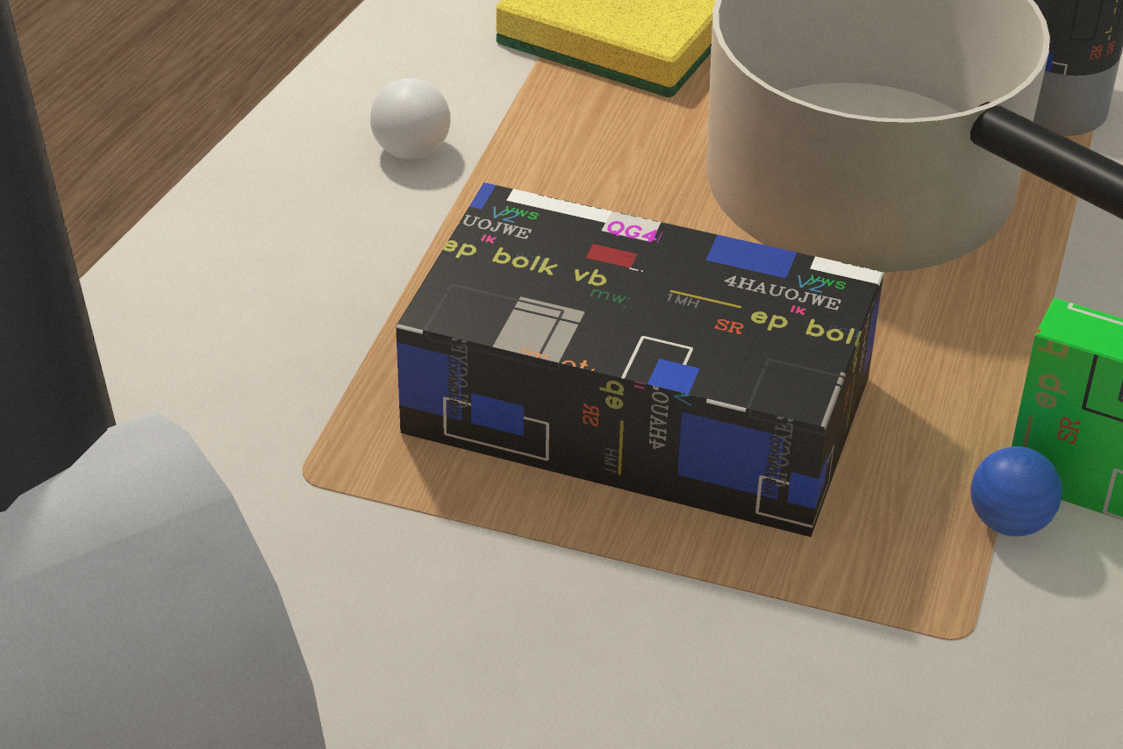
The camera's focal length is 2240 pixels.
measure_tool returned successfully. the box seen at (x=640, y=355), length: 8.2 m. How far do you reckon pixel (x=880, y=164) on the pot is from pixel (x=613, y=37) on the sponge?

8.5 in.

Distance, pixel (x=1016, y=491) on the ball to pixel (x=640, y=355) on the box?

6.8 in.

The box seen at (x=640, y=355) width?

5.1 in.

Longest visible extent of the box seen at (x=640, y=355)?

I think there's been a mix-up: it looks like 8.2 in, not 8.2 m.

